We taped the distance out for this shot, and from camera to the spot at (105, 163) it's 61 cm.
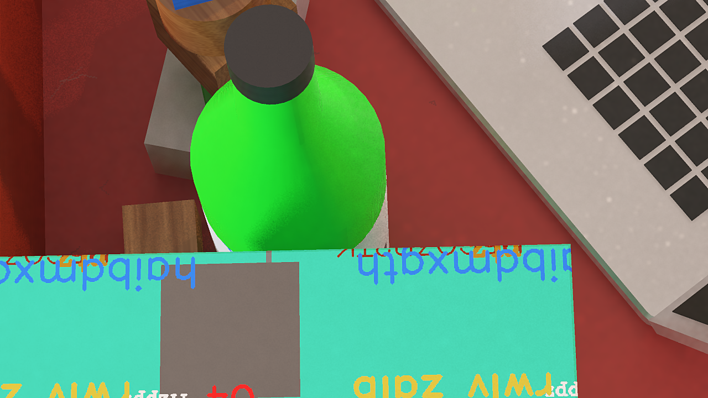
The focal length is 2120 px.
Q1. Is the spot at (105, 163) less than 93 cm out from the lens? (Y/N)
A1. Y.

